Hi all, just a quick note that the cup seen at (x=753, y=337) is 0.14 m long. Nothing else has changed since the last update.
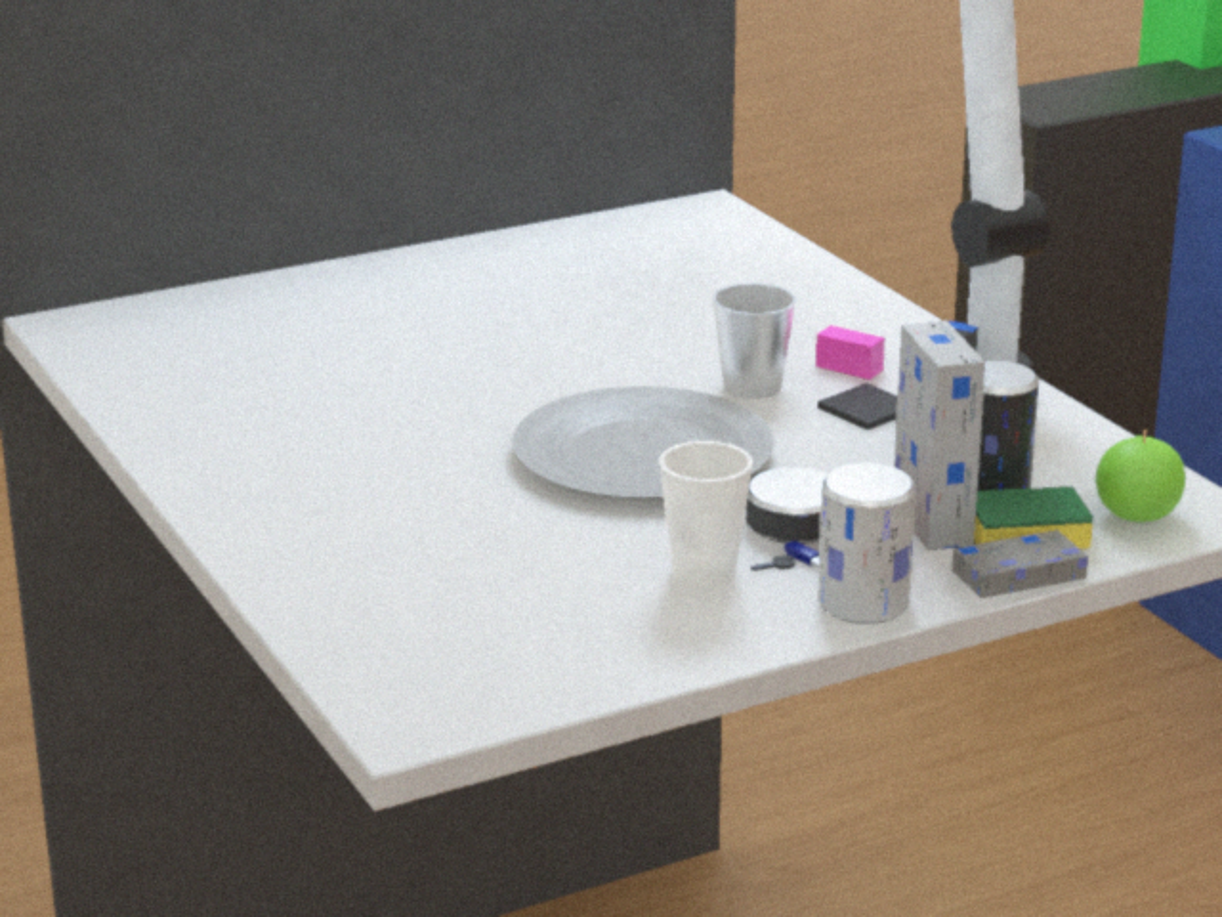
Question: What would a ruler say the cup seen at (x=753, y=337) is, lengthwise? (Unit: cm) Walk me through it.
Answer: True span ≈ 14.0 cm (from the question)
There's nothing to calculate: the length is 14.0 cm.
